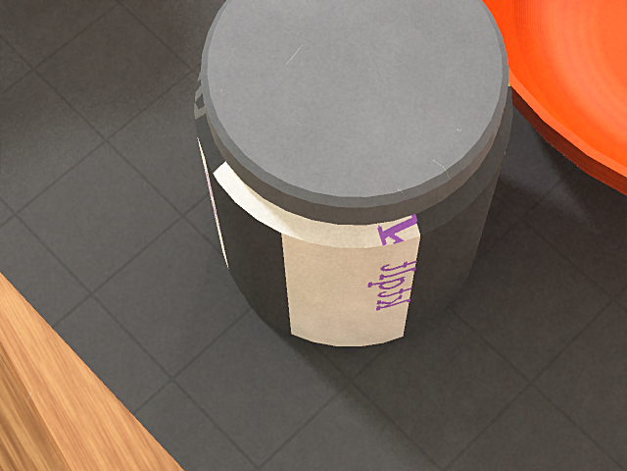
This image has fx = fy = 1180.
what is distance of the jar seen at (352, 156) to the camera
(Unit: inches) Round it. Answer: approximately 12 inches
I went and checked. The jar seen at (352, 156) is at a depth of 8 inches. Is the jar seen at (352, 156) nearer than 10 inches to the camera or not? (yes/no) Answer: yes
